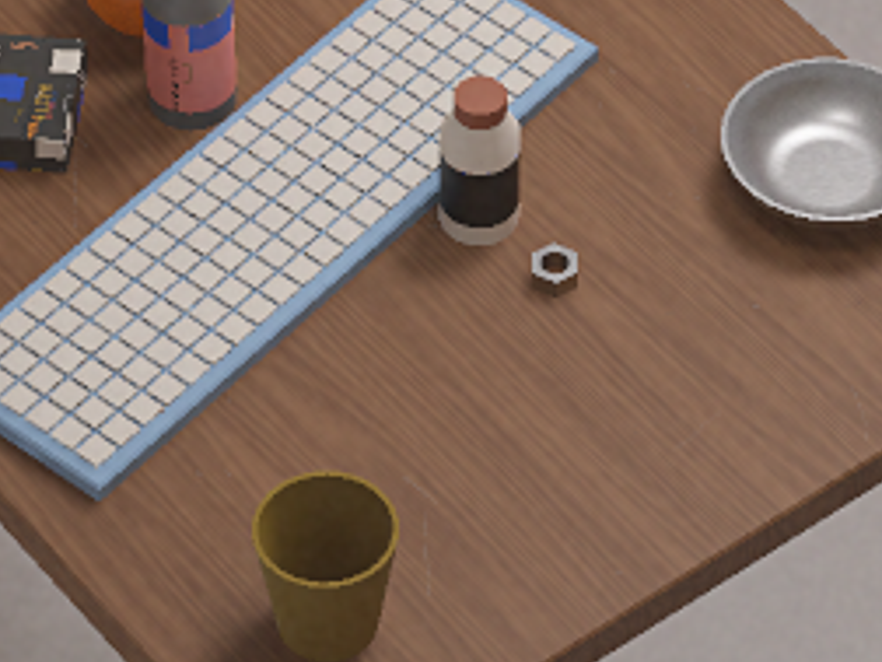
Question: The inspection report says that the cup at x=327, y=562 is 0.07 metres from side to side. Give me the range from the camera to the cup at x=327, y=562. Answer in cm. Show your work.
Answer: Real size = 7.0 cm (your figure)
Endpoints: (260, 565), (390, 565)
Apparent size = 390 − 260 = 130 px
Focal length ≈ 4970 px
Distance = focal length × real size / apparent size = 4970 × 7.0 / 130 = 267.6 cm
